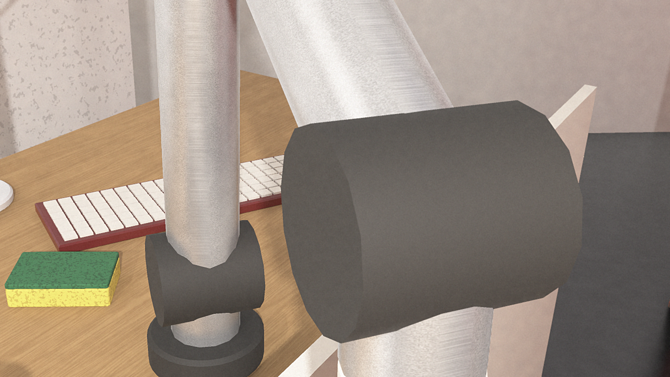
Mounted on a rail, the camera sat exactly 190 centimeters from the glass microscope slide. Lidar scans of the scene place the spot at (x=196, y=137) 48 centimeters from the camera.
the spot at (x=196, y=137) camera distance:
48 centimeters
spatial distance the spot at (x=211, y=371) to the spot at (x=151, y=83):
225 centimeters
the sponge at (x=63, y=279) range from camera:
63 centimeters
